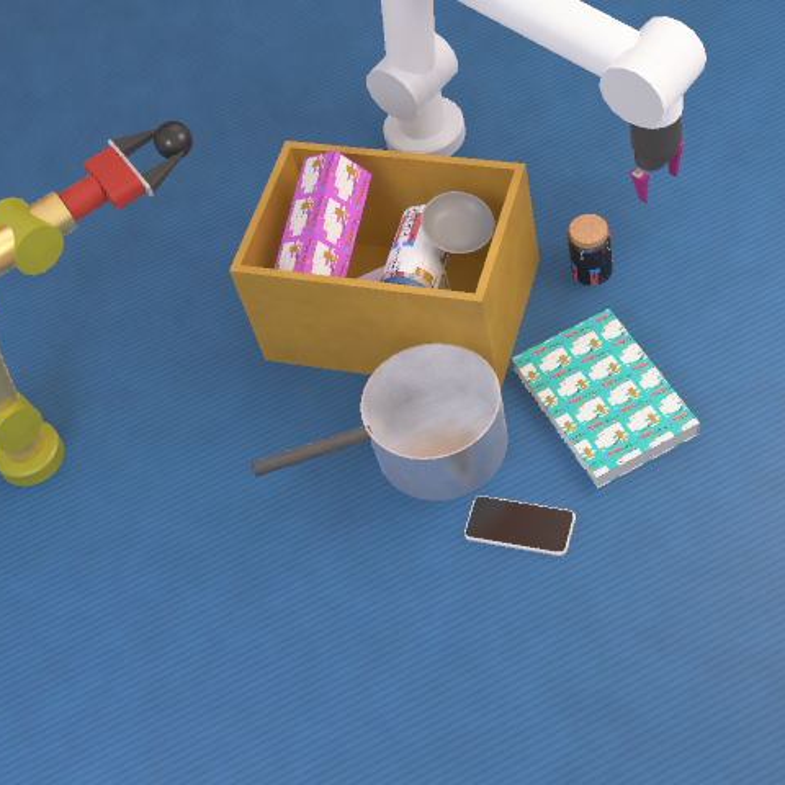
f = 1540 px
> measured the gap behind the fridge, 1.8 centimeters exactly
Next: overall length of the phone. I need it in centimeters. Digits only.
14
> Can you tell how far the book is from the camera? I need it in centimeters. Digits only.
223
